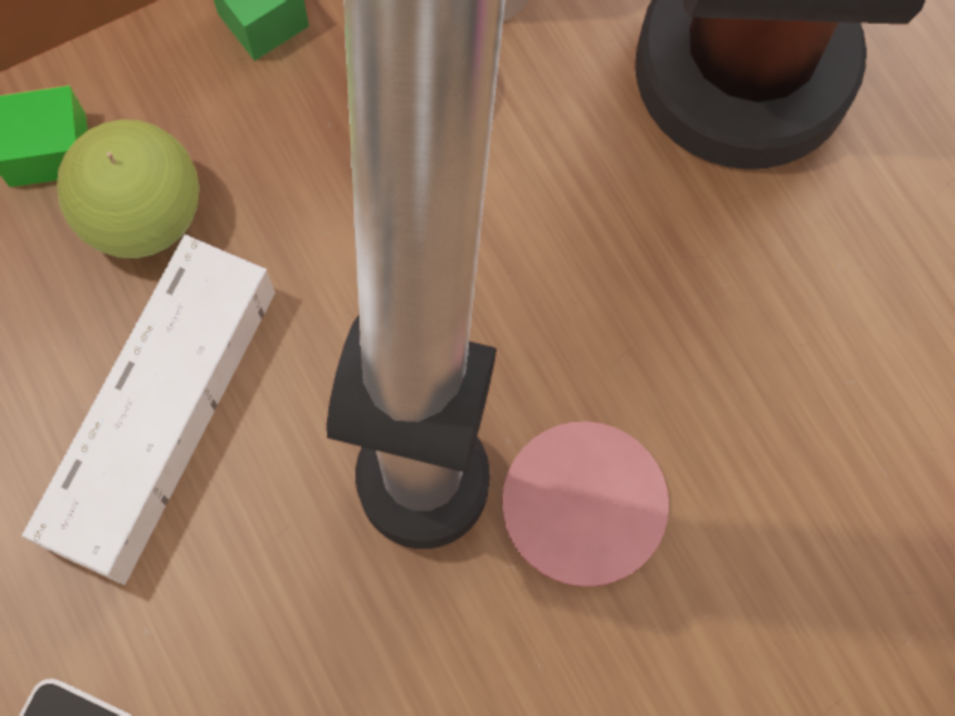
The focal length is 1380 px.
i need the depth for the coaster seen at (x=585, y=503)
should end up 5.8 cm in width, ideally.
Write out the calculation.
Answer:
True size ≈ 8.8 cm
Edges: (503, 504), (667, 504)
Size in pixels = 667 − 503 = 164 px
Depth = focal length × true size ÷ size in pixels = 1380 × 8.8 ÷ 164 = 74.0 cm
